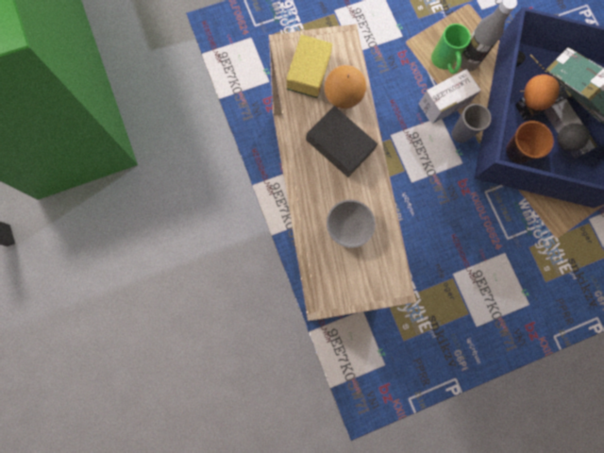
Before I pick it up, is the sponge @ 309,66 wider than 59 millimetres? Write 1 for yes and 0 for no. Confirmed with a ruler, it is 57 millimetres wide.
0

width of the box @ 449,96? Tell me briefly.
71 millimetres

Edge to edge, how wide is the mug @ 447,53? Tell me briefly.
58 millimetres wide.

